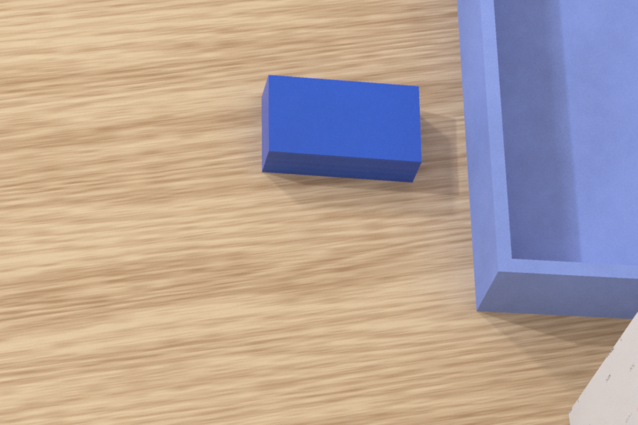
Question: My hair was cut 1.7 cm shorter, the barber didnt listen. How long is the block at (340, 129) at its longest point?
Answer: Approx. 7.7 cm.

